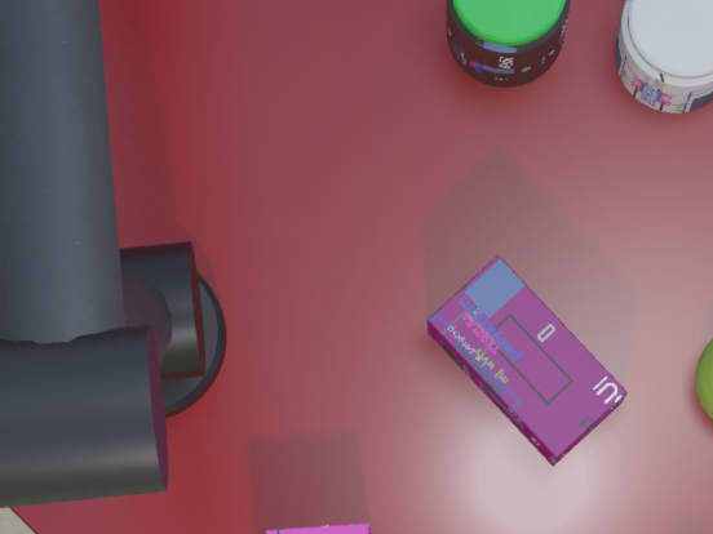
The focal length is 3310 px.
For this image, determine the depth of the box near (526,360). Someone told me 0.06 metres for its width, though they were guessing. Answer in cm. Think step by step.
True size ≈ 7.1 cm
Endpoints: (487, 396), (563, 325)
Size in pixels = √((563 - 487)² + (396 - 325)²) = 104 px
Distance = focal length × true size / size in pixels = 3310 × 7.1 / 104 = 226.0 cm
